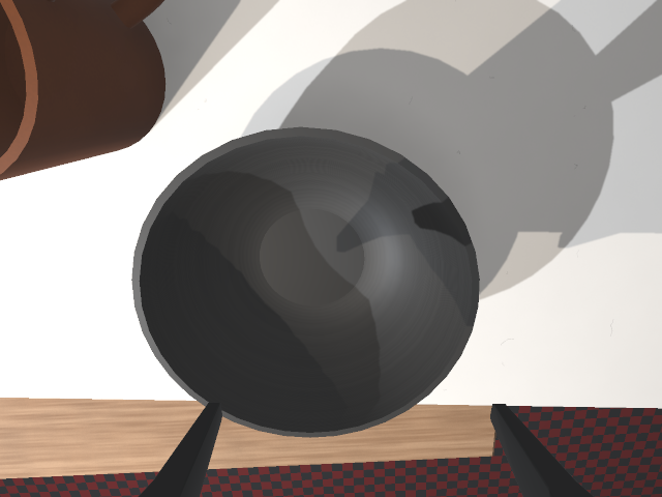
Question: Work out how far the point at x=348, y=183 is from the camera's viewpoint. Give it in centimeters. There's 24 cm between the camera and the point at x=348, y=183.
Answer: 24

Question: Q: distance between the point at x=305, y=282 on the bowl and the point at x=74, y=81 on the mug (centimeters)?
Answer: 17.1

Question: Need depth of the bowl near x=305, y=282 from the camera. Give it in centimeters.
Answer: 27.5

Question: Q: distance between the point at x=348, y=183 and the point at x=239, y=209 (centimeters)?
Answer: 7

